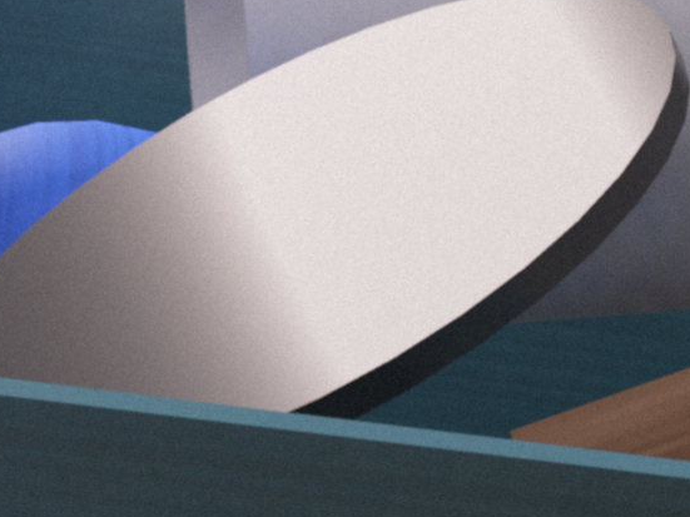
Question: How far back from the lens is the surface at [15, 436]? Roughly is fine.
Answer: Around 13 inches.

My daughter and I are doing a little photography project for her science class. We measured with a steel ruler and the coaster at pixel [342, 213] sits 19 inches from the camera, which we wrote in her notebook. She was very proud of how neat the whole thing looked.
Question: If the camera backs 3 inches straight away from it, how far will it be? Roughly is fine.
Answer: 22 inches.

